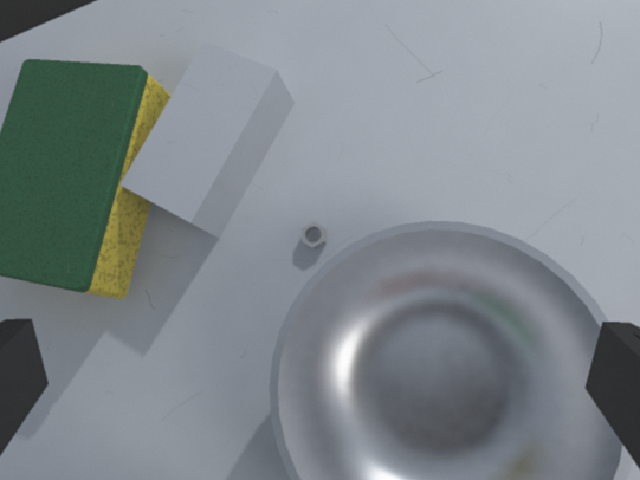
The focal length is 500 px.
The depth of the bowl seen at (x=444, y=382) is 18.6 centimeters.
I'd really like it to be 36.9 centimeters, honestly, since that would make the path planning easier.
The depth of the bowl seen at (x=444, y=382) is 18.6 centimeters.
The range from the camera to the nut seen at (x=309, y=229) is 21.1 centimeters.
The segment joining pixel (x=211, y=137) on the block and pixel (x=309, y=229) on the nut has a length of 5.5 centimeters.
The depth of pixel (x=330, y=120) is 22.2 centimeters.
